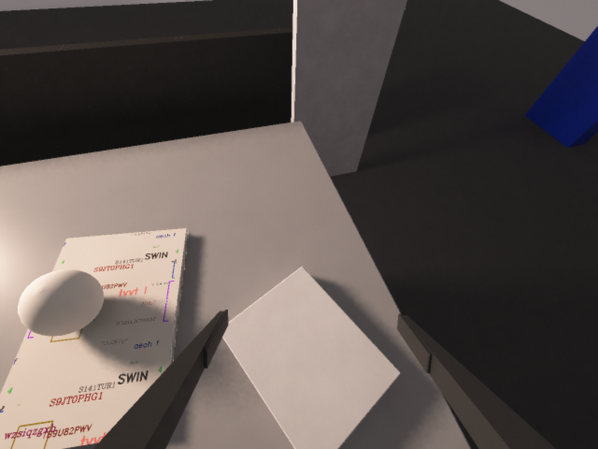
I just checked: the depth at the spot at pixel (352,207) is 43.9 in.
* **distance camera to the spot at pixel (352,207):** 43.9 in.
